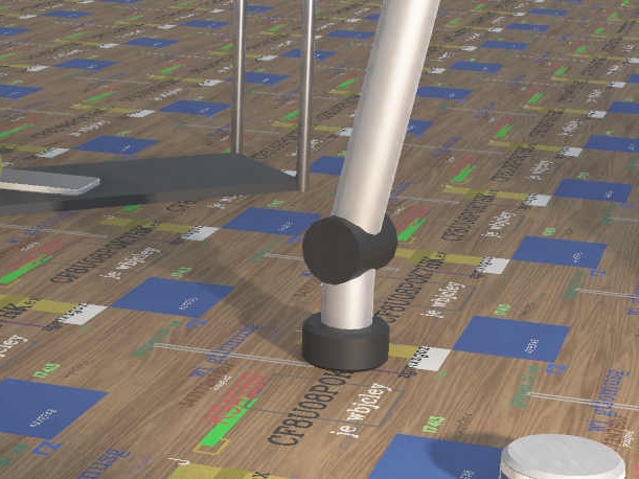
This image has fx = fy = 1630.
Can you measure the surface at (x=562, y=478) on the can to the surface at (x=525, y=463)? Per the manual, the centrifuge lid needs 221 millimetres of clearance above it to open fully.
around 29 millimetres
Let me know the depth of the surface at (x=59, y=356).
around 1401 millimetres
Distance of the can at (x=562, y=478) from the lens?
around 1102 millimetres
